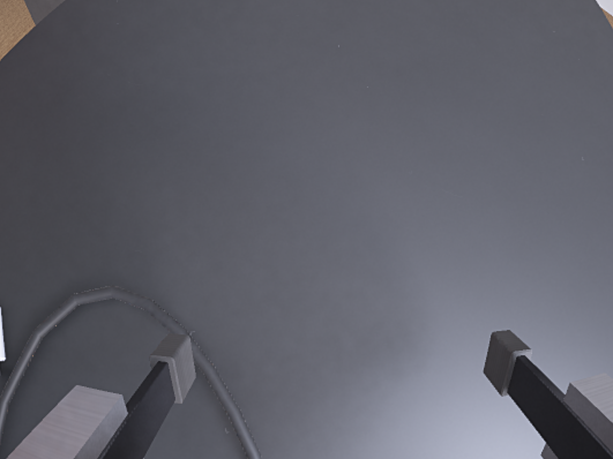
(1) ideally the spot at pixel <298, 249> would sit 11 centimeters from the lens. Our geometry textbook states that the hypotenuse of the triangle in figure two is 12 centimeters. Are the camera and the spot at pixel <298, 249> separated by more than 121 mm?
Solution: yes
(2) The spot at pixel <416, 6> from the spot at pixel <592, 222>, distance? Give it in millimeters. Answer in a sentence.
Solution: I get 211 mm.
